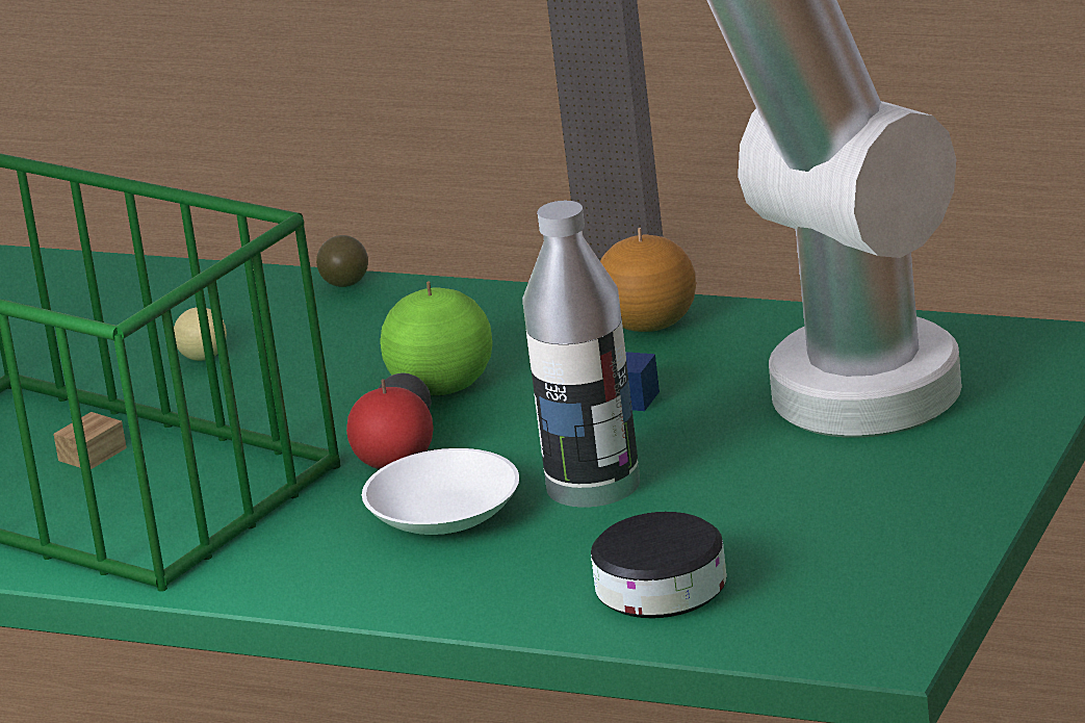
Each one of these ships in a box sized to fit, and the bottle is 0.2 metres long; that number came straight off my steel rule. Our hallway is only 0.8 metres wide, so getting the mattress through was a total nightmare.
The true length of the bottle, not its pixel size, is 0.2 metres.
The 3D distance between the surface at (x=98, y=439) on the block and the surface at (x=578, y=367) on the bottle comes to 0.4 metres.
